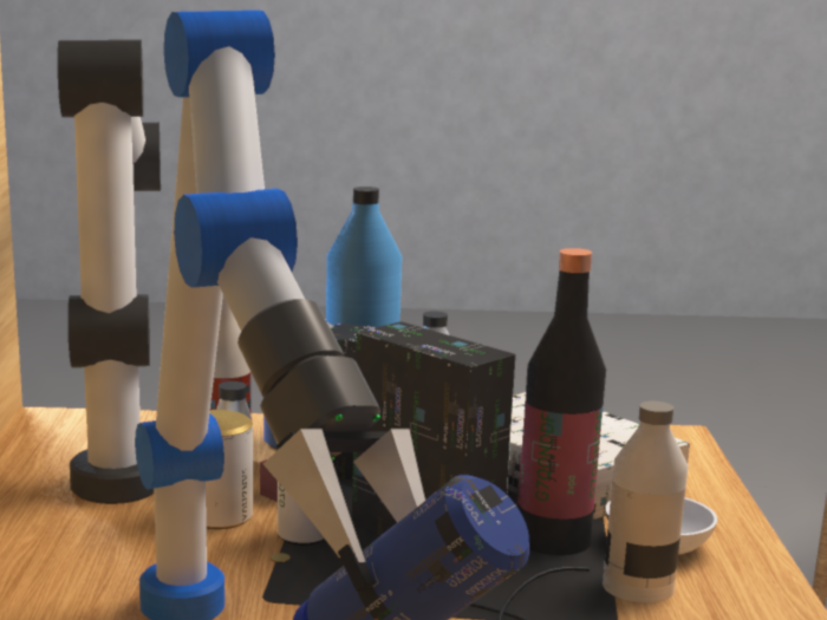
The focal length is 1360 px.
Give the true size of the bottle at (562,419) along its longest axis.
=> 30.7 centimetres.
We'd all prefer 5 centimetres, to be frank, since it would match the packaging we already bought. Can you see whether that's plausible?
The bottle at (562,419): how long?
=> 30.7 centimetres.
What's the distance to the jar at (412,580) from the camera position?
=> 74.7 centimetres.
